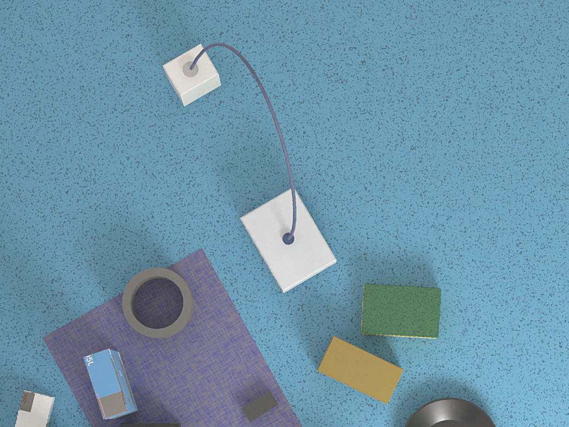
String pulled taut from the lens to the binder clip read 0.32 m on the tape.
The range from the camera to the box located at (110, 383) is 2.7 m.
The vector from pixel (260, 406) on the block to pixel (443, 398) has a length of 0.3 m.
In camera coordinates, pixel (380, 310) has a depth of 2.9 m.
